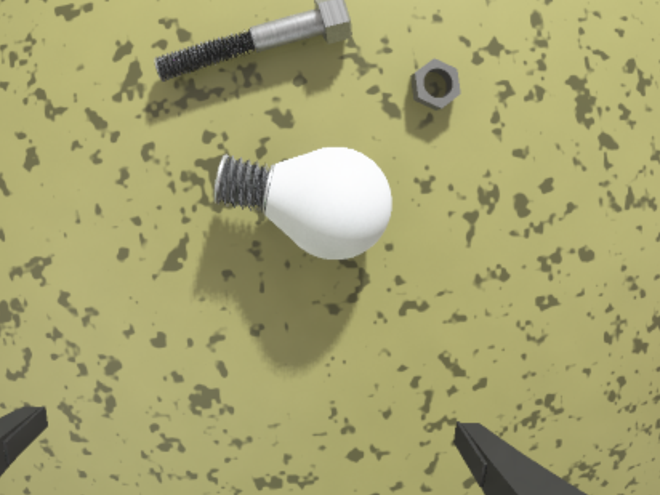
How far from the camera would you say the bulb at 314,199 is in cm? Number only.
13
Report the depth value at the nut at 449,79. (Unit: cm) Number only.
15.1
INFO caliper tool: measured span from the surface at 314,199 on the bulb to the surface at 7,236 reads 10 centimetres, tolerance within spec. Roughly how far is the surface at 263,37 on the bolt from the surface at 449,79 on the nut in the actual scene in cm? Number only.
5.3
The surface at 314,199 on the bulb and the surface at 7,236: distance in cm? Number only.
10
